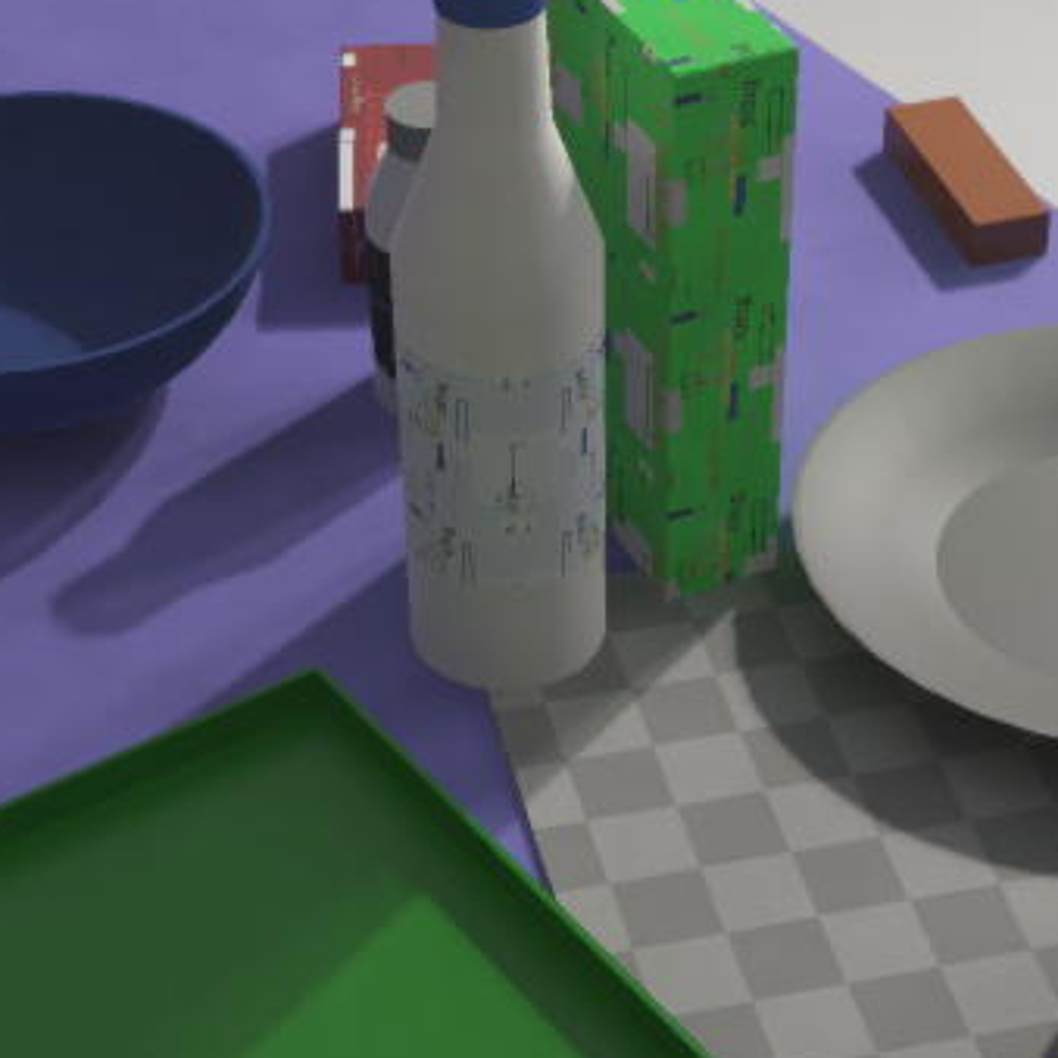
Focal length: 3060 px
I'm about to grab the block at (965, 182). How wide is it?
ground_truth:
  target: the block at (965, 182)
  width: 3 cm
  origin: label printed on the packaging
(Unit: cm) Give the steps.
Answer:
Real size = 3.0 cm (your figure)
There's nothing to calculate: the width is 3.0 cm.
